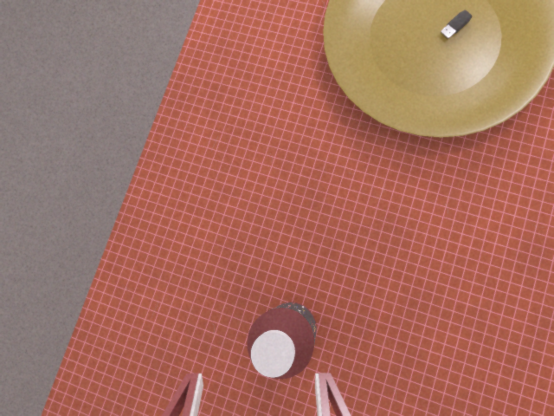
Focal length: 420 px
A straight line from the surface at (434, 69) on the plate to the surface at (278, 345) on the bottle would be 37.1 centimetres long.
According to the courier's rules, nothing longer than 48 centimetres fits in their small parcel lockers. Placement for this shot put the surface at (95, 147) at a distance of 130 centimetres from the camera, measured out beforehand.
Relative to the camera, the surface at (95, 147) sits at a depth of 130 centimetres.
